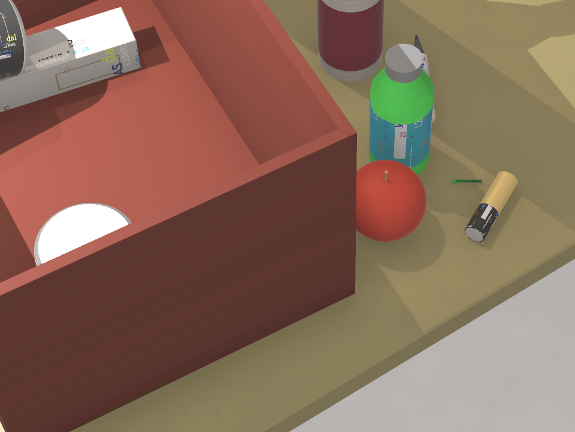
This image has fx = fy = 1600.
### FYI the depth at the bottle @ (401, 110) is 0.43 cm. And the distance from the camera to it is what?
About 128.9 cm, going by the photo. Is 0.43 cm a typo?

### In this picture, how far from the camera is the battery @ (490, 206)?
It's roughly 132.8 cm from the lens.

